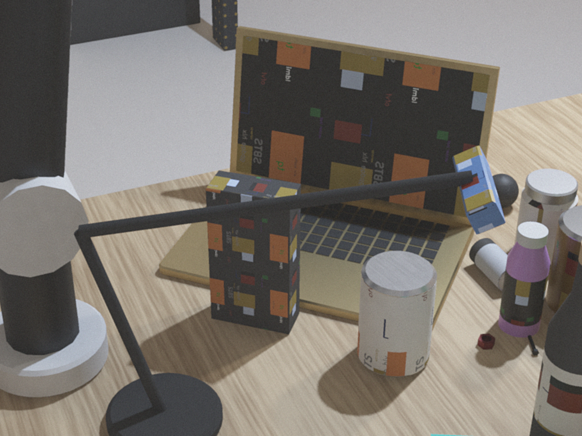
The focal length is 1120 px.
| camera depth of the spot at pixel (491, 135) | 1.55 m |
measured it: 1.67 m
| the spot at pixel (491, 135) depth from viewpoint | 1.67 m |
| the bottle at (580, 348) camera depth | 1.03 m |
